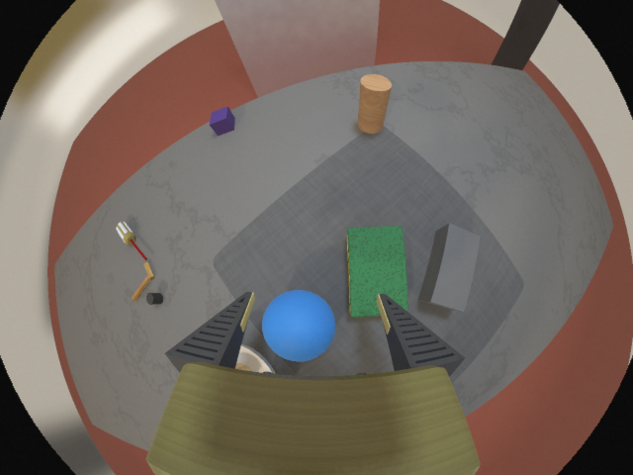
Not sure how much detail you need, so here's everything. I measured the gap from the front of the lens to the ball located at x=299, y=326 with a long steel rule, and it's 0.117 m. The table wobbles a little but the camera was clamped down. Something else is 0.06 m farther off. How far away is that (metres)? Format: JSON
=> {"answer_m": 0.177}
